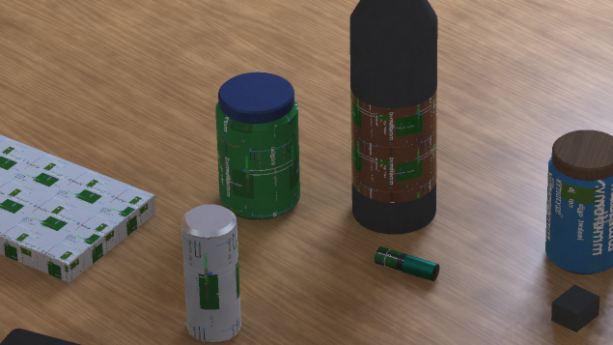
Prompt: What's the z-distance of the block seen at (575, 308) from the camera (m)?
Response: 2.55

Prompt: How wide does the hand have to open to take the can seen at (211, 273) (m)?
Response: 0.05

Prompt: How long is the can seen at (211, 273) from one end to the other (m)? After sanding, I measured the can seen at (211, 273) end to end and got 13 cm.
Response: 0.13

